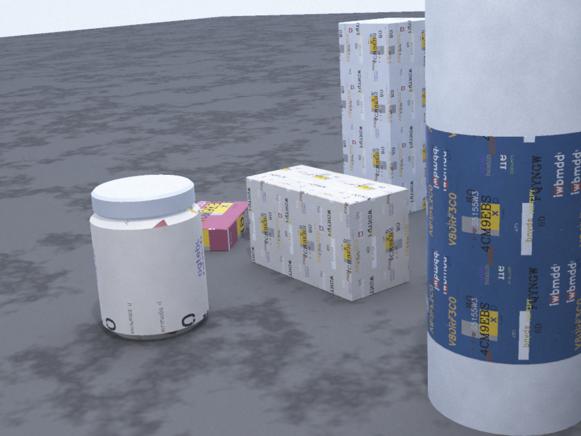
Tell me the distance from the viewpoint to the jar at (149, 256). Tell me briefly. Maybe 21.1 inches.
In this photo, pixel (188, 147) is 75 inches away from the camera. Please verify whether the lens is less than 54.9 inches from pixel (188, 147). nope
